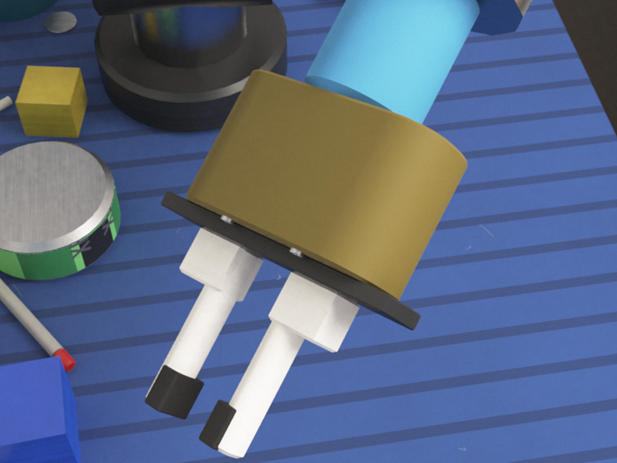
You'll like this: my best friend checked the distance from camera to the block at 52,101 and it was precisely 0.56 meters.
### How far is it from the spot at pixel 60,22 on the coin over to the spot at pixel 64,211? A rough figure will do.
roughly 0.18 meters

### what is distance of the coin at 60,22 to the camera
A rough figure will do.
roughly 0.64 meters

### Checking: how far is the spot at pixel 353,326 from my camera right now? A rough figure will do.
roughly 0.5 meters

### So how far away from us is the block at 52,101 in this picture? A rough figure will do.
0.56 meters

